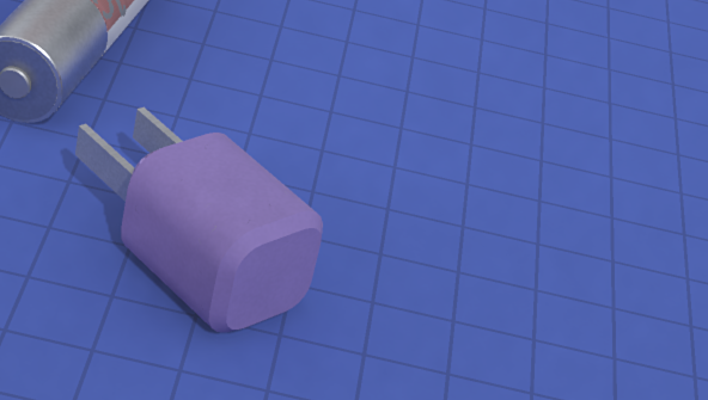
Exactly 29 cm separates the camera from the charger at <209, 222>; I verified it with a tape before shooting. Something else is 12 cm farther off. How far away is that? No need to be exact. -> Going by the figure you gave, it's 41 cm.
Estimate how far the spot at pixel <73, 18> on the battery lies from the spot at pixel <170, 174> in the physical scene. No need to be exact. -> Straight line: 6 cm.
